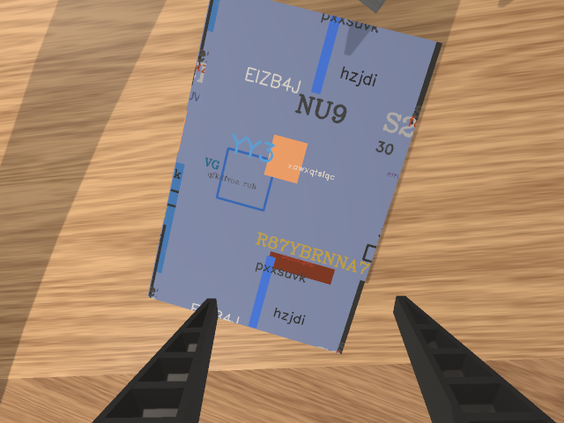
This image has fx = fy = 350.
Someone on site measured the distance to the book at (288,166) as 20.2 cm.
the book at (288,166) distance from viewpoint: 20.2 cm
